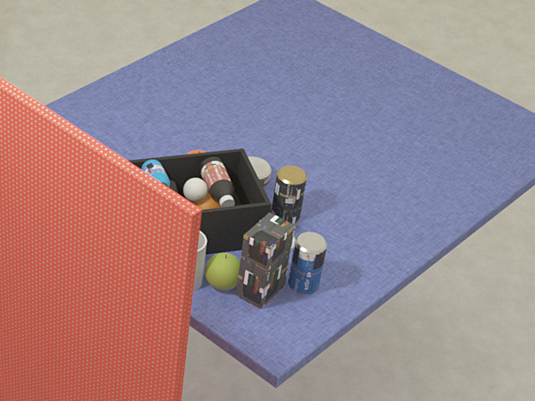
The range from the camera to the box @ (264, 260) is 8 feet.
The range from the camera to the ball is 8.7 feet.
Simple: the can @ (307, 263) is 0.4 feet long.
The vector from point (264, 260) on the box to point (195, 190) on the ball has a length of 0.8 feet.
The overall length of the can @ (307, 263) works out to 0.4 feet.
